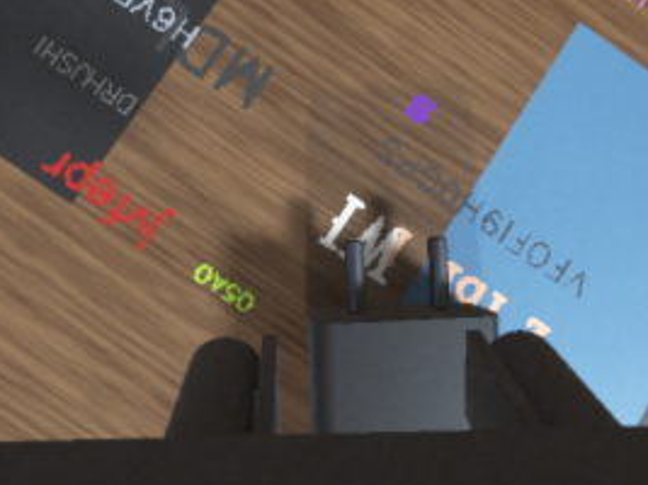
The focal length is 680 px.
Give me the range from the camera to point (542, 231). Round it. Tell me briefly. Estimated at 17 centimeters.
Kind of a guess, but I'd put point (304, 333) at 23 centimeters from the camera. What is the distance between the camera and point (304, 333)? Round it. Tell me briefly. Around 16 centimeters.
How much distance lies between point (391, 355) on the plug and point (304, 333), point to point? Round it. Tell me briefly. Straight line: 3 centimeters.
